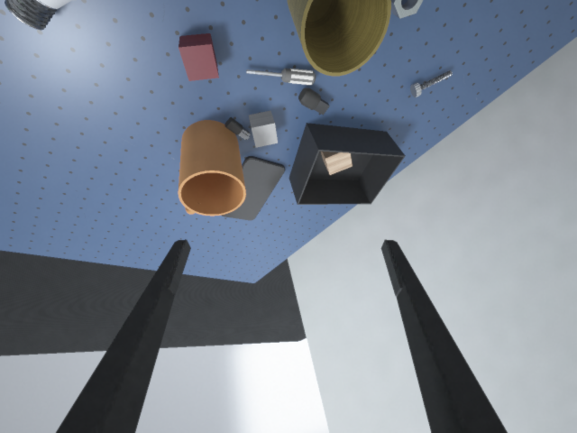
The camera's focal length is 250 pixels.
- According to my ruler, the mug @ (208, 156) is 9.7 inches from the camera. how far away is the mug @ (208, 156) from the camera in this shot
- 9.7 inches
